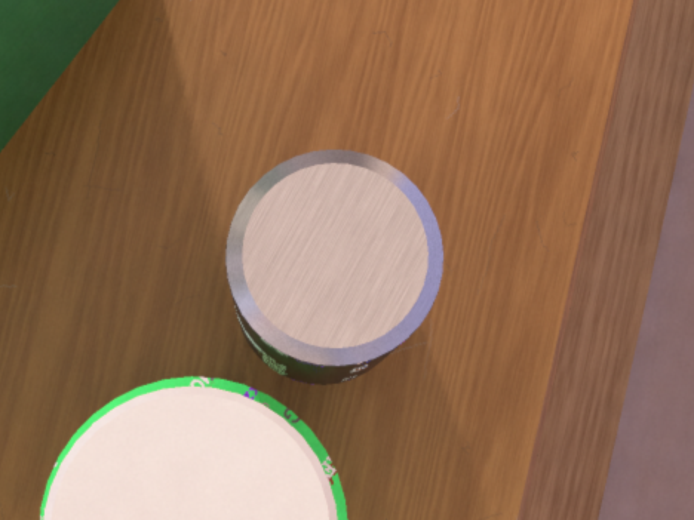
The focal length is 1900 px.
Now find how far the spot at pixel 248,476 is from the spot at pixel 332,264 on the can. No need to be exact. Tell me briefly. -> roughly 0.05 m
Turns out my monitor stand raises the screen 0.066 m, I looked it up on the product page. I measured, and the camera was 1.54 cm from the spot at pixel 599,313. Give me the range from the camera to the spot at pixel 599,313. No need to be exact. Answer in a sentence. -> It looks closer to 1.54 m, so I'd double-check that 1.54 cm.
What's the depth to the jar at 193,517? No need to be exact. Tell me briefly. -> Approximately 0.45 m.
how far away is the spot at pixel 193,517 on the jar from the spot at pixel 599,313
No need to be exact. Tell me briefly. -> Roughly 1.11 m in a straight line.
